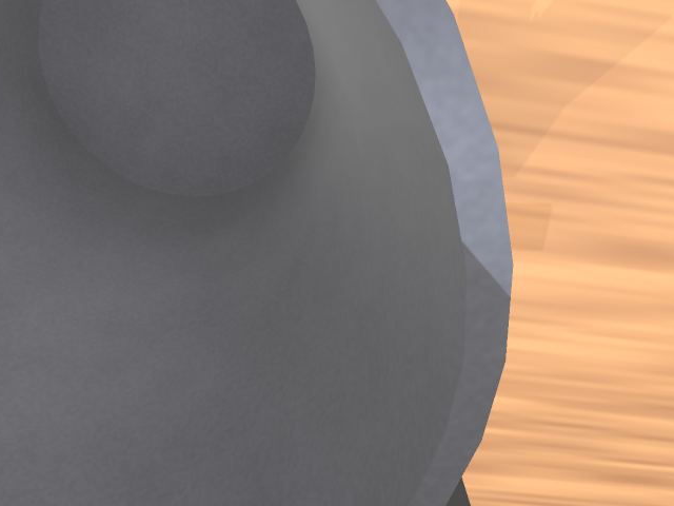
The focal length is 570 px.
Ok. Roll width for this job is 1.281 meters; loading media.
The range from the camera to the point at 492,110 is 0.132 meters.
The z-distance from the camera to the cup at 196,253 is 0.12 meters.
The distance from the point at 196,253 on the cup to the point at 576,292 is 0.102 meters.
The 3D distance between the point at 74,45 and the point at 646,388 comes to 0.179 meters.
